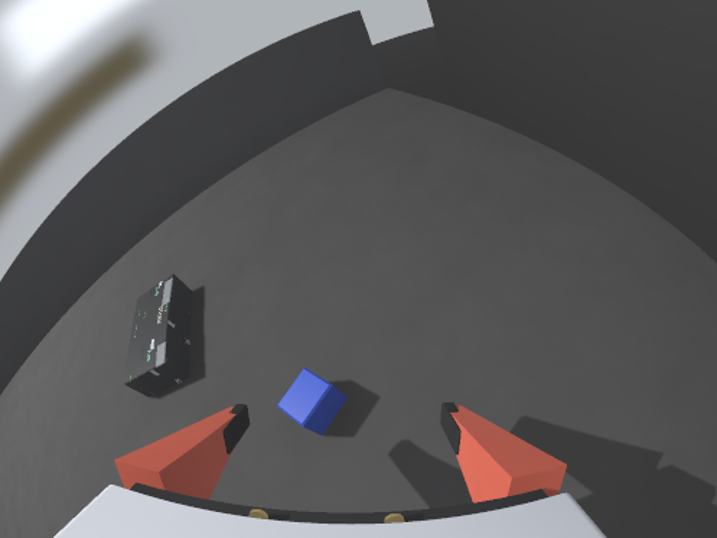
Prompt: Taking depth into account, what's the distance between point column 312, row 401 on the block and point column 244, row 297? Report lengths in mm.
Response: They're about 163 mm apart.

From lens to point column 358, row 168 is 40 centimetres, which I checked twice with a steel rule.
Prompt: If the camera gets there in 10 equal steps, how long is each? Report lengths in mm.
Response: Going by the figure you gave, it's 40 mm.

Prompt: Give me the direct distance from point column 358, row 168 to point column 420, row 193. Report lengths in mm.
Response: It comes to 109 mm.

